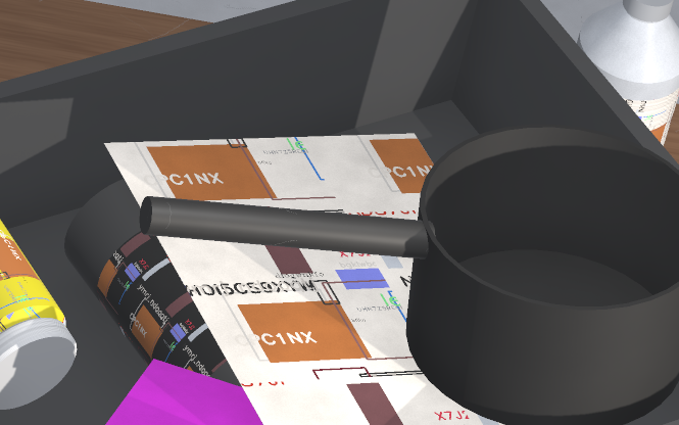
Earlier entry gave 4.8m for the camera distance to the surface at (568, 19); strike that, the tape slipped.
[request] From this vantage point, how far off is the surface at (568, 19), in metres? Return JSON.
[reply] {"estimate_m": 5.01}
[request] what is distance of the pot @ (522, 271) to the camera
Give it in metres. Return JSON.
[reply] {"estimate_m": 3.49}
